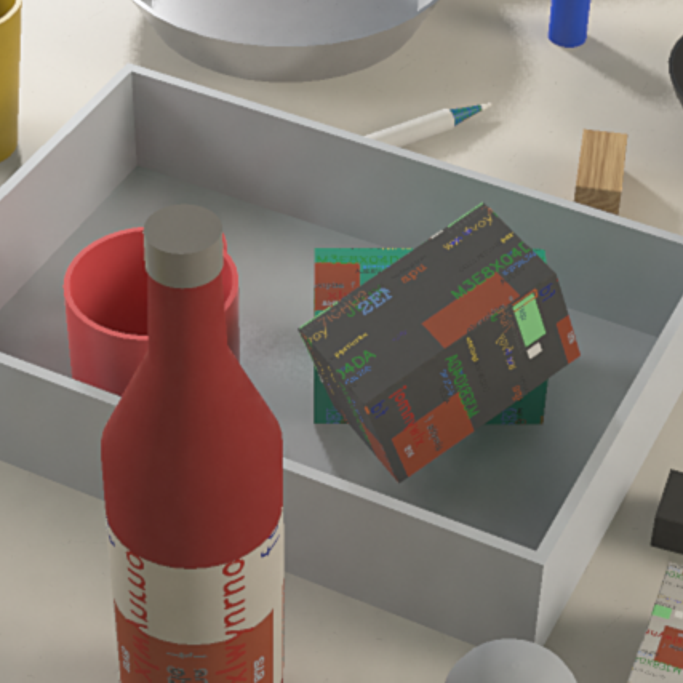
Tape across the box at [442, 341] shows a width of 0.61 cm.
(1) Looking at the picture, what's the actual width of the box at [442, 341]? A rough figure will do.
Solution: It looks closer to 13 cm, so I'd double-check that 0.61 cm.
